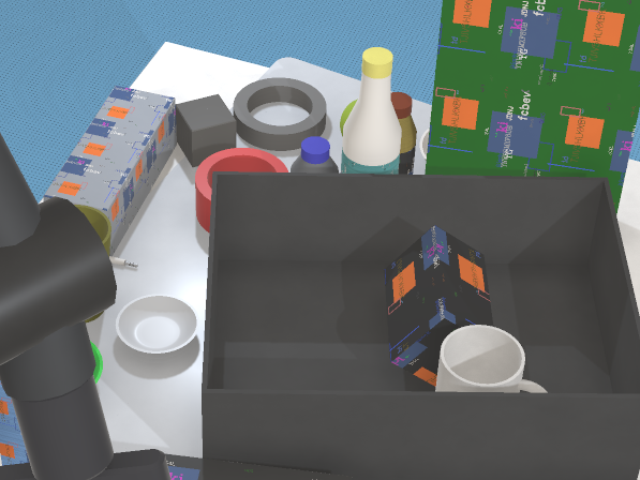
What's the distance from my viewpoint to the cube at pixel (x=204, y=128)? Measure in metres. 1.77
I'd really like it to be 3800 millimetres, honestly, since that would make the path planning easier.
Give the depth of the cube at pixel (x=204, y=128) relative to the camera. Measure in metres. 1.77
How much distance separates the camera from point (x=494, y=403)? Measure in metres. 1.41
